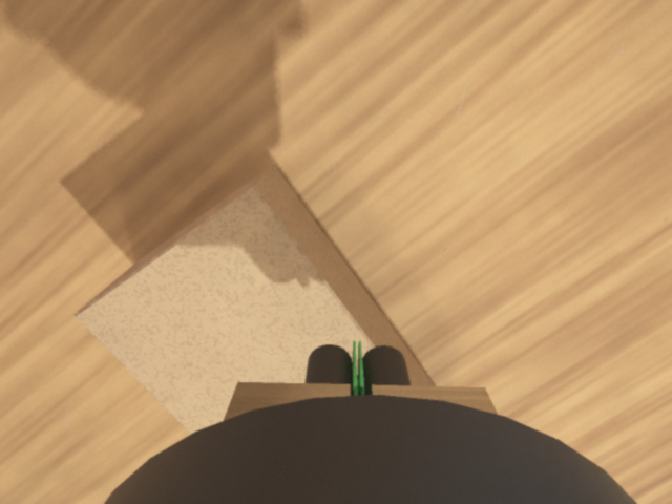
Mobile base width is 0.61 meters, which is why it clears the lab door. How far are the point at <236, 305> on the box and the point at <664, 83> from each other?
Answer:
0.166 meters
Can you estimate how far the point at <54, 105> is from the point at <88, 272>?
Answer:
0.063 meters
